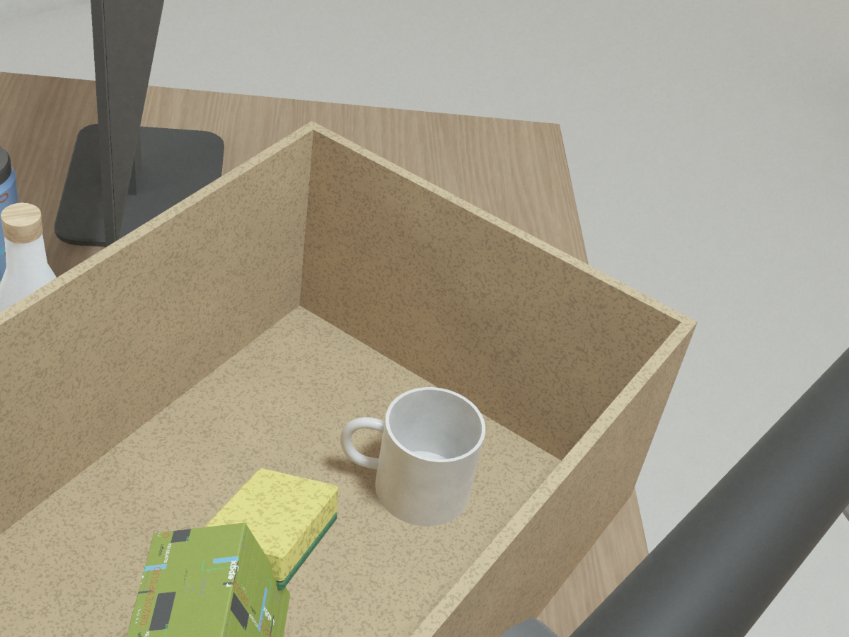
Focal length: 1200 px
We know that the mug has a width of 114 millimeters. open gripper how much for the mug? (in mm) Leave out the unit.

114

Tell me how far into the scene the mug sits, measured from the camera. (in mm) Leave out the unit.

1100

